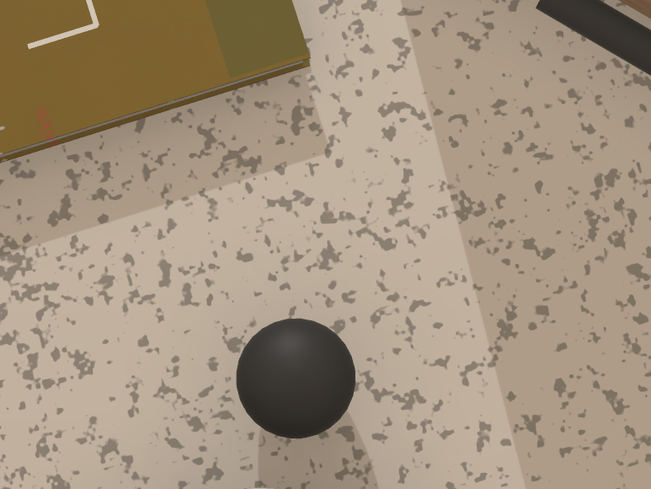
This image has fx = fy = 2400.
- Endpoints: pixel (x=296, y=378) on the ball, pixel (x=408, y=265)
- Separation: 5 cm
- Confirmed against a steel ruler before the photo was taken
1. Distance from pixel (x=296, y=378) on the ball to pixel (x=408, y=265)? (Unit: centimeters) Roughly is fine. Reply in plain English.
Measured in 3D, the distance from pixel (x=296, y=378) on the ball to pixel (x=408, y=265) is 5 cm.
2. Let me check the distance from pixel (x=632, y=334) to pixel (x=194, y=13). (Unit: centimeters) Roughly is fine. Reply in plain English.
The Euclidean distance from pixel (x=632, y=334) to pixel (x=194, y=13) measures 13 cm.
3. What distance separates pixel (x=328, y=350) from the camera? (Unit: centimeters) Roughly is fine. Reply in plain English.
The range from the camera to pixel (x=328, y=350) is 57 cm.
